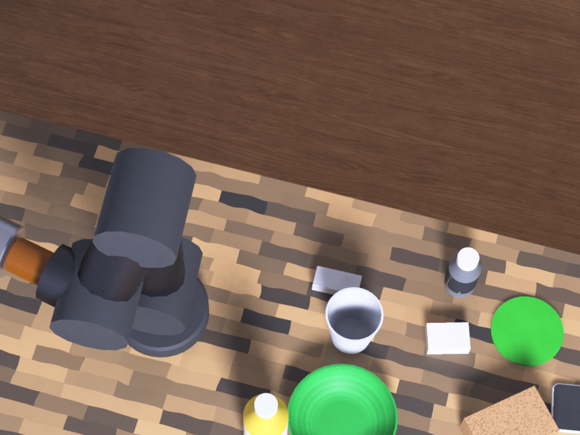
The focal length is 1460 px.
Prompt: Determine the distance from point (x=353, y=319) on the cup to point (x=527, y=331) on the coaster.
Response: approx. 0.25 meters

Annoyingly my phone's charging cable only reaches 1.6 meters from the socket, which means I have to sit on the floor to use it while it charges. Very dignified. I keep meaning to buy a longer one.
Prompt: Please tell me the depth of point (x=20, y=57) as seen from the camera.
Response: approx. 2.99 meters

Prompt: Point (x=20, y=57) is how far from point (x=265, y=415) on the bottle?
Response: approx. 1.38 meters

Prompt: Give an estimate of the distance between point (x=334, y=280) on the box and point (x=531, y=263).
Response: approx. 0.29 meters

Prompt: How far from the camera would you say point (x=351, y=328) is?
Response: approx. 2.07 meters

